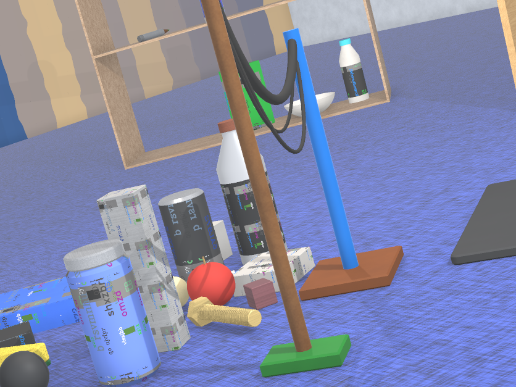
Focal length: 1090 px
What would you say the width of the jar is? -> 70 mm
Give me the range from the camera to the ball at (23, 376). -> 1188 mm
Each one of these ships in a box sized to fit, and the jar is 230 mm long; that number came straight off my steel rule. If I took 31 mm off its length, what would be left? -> 199 mm
